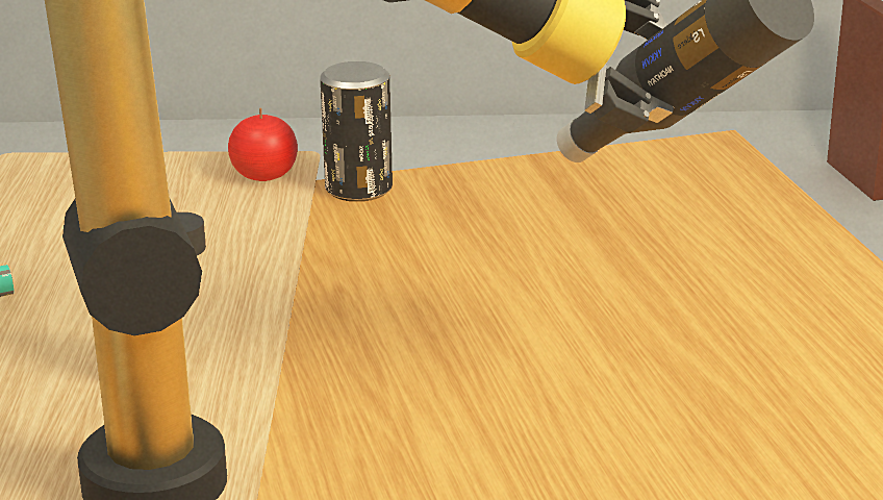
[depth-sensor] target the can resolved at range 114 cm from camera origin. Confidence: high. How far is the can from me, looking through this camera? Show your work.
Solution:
Distance from the camera = 114.0 cm, as given
No estimate is needed, so the answer is 114.0 cm.
